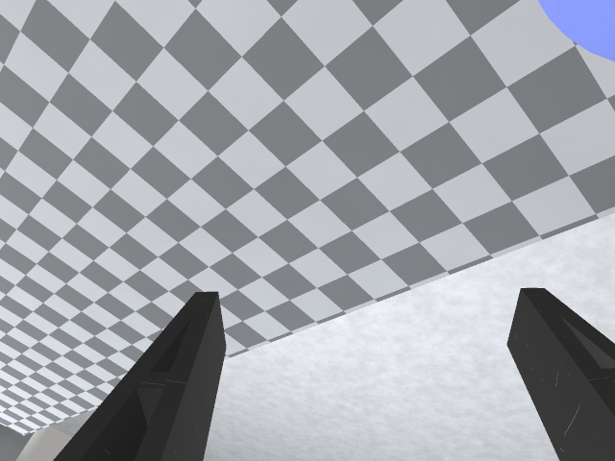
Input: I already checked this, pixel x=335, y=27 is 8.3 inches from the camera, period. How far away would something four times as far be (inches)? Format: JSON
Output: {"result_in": 33.2}
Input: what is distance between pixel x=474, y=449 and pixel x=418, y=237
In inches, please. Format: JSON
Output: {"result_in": 99.2}
